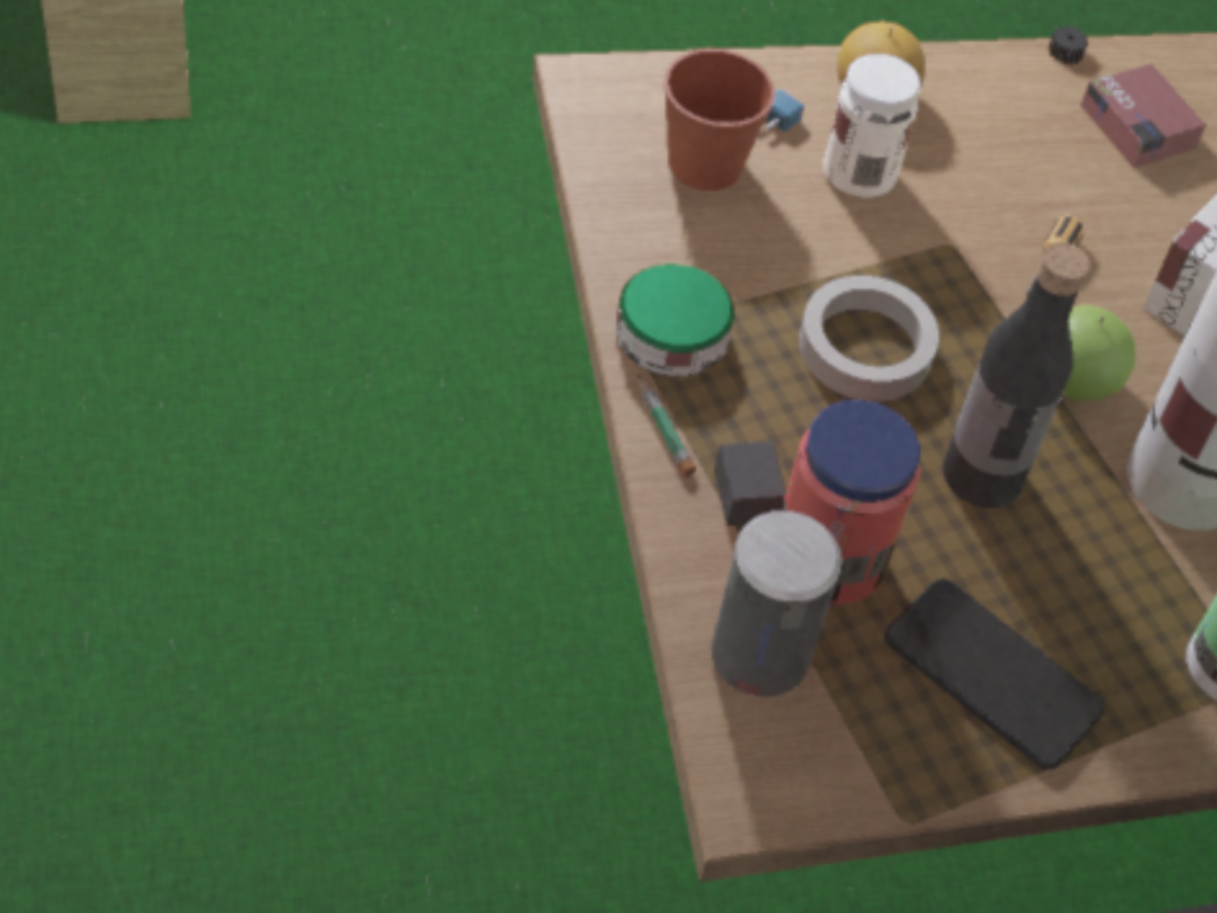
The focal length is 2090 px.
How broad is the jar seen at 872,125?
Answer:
0.06 meters.
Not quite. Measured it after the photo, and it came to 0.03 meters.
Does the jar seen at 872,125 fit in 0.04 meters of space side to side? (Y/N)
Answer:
Y.
